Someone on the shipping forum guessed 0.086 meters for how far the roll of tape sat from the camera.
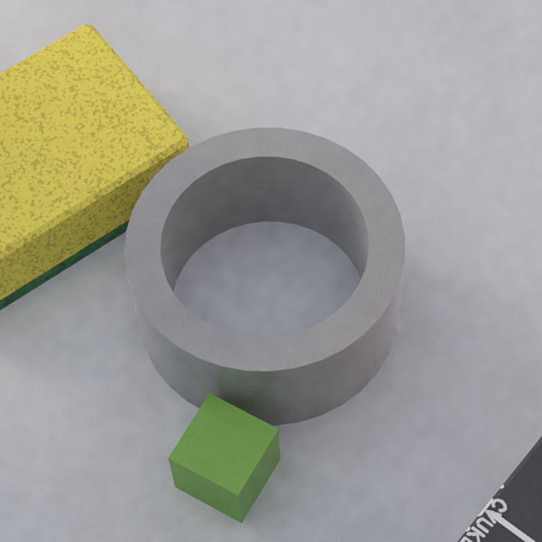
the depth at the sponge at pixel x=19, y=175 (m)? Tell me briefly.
Depth: 0.596 meters.

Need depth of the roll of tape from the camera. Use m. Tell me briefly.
The camera is 0.603 meters from the roll of tape.

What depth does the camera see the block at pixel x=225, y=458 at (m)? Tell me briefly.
It's about 0.543 meters away.

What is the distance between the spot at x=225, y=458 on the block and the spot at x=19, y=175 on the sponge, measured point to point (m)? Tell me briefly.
Estimated: 0.14 meters.

